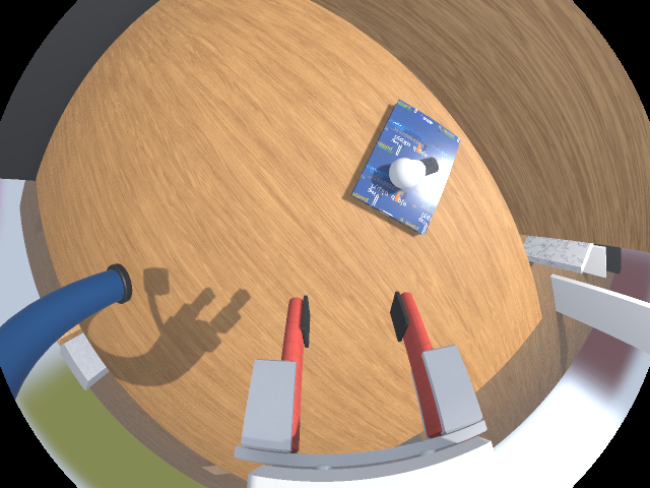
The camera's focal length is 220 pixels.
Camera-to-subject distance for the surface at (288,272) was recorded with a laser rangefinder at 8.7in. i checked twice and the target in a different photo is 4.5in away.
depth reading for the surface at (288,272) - 8.7in
